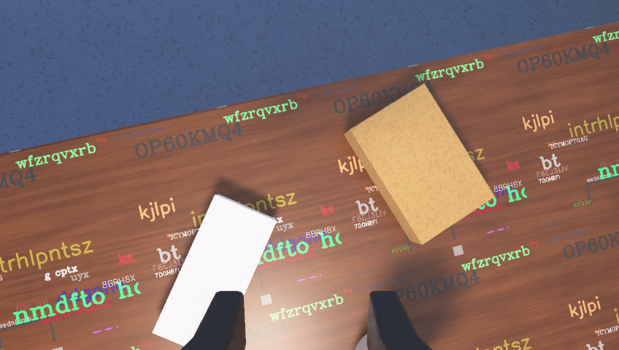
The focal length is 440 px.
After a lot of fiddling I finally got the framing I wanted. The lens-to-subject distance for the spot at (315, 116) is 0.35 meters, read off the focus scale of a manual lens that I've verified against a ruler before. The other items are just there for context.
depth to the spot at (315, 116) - 0.35 meters
